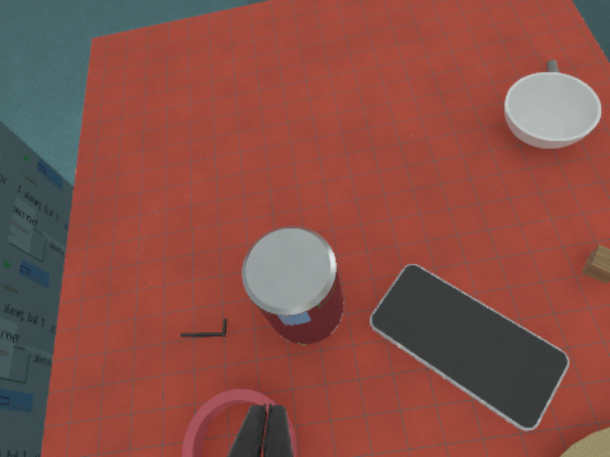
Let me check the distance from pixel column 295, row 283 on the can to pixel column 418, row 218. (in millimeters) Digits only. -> 188
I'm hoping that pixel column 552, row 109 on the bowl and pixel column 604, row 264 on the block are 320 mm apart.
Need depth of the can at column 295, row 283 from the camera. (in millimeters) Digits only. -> 343
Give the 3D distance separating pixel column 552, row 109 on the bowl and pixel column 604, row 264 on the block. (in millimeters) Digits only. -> 190
